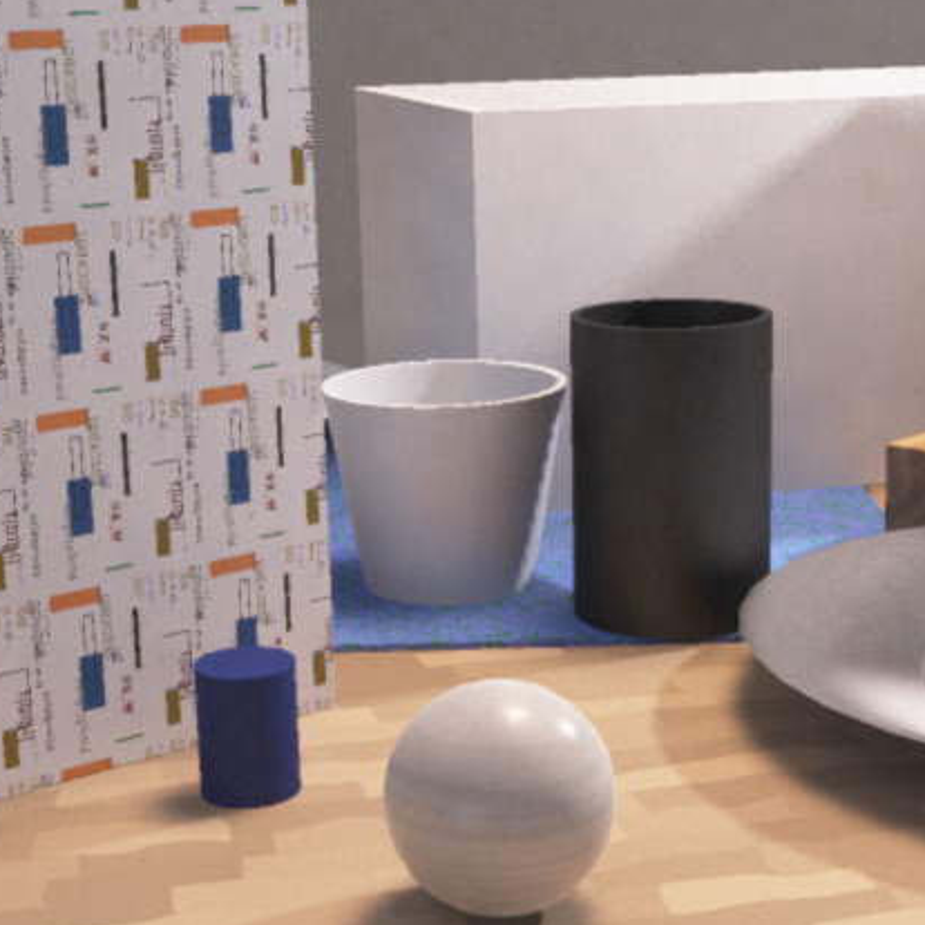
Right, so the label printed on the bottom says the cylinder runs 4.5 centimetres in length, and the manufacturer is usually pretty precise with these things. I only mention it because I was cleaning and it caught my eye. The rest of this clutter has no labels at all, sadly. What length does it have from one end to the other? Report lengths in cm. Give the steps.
True size = 4.5 cm (your figure)
No estimate is needed, so the answer is 4.5 cm.
